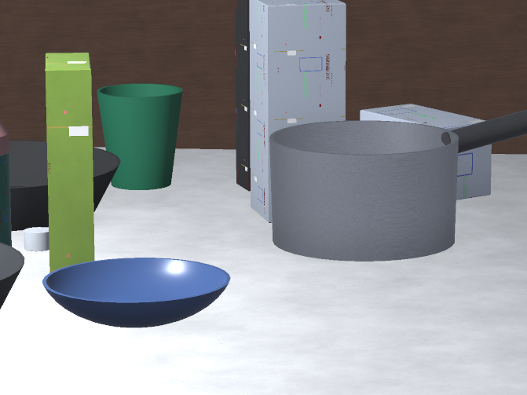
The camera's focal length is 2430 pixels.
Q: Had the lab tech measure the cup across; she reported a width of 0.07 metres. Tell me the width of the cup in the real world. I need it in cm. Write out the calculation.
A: Real span = 7.0 cm, as given
So the width is 7.0 cm.
